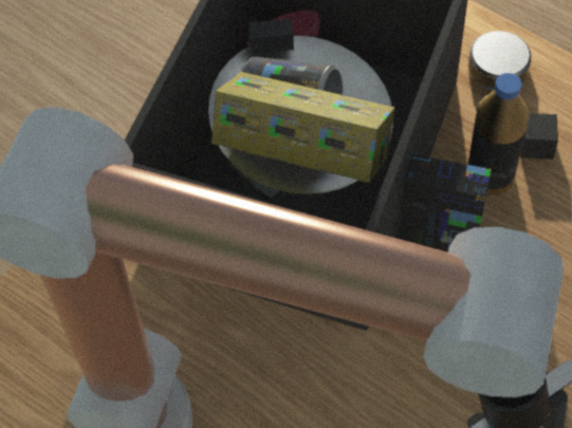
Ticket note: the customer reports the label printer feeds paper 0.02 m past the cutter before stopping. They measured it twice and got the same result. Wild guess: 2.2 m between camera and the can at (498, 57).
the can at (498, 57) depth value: 1.59 m
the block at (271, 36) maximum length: 0.06 m
